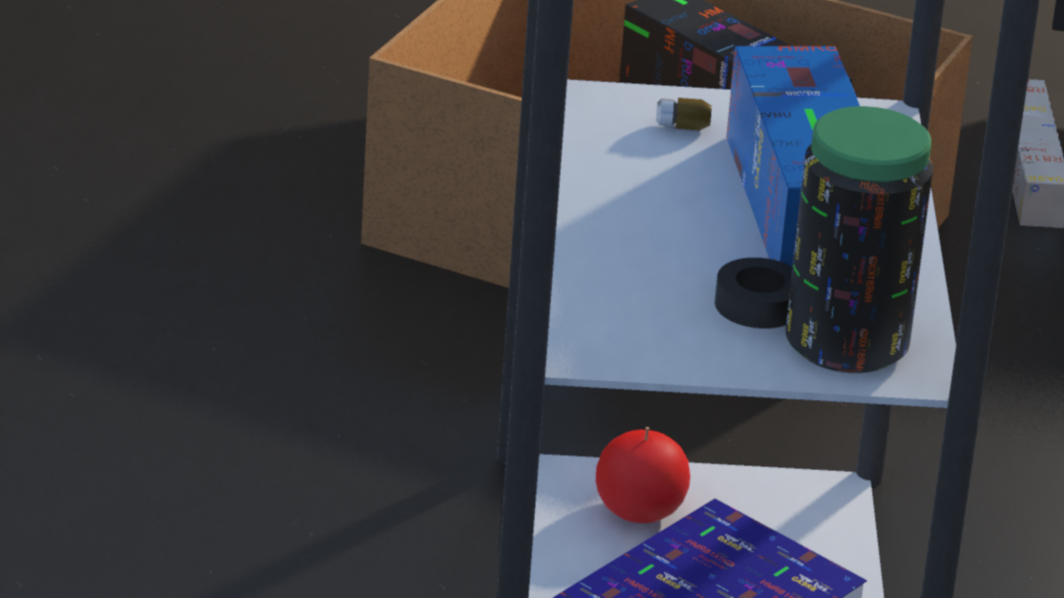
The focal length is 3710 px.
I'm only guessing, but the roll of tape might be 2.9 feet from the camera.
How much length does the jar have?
0.5 feet
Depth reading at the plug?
8.3 feet
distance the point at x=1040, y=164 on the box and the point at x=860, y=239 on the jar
3 feet
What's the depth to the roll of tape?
7.6 feet
